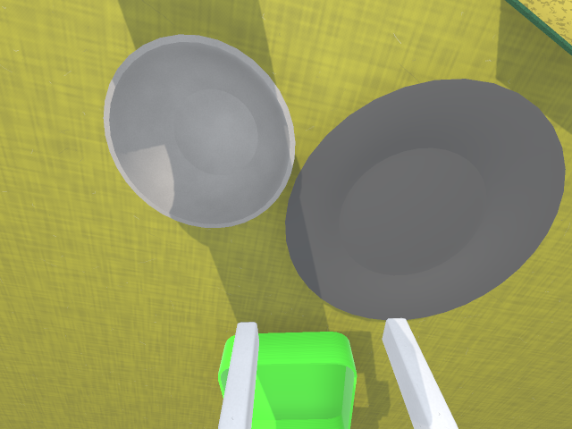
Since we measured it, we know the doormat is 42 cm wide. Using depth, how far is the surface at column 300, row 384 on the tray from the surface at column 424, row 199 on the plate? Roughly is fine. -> 26 cm
